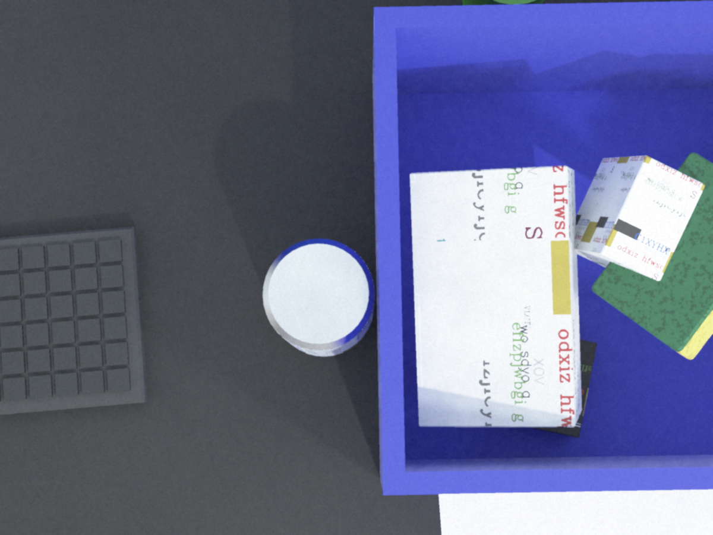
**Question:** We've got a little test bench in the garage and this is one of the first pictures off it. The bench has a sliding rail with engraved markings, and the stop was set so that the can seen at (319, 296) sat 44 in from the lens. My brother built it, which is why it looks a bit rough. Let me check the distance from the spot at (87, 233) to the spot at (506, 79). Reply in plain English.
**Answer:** I get 17.8 in.

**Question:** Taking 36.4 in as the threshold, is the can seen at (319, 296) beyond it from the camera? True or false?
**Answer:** True.

